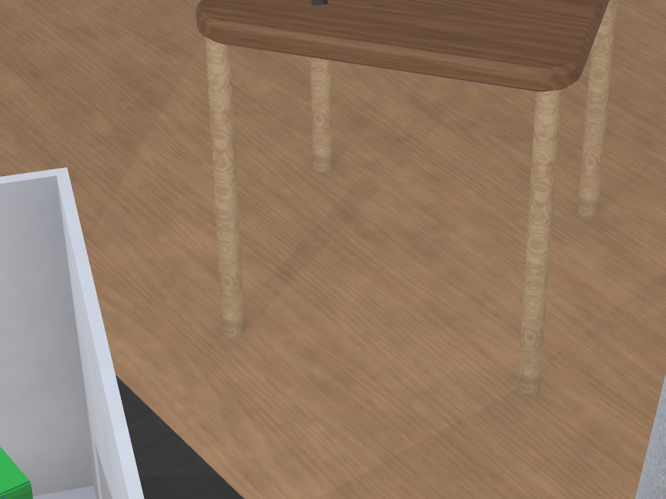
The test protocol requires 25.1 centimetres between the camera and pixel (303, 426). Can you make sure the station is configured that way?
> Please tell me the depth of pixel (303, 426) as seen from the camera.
~224.6 centimetres
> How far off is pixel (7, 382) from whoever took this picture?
~102.6 centimetres
